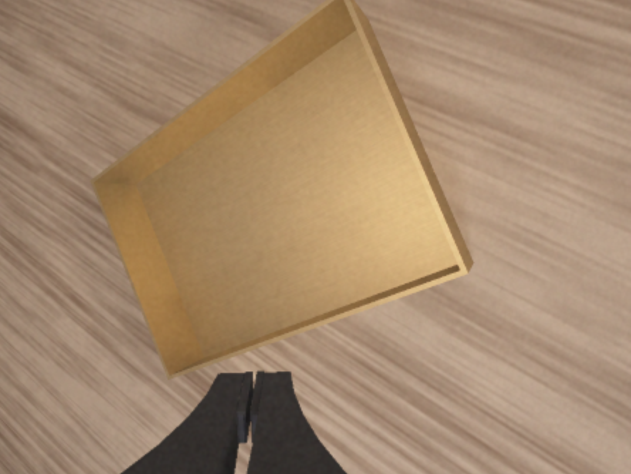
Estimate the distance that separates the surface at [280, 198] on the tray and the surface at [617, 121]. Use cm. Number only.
16.5
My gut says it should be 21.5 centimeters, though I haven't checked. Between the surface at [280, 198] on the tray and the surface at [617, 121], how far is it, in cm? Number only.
16.5
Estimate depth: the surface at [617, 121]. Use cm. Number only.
19.2
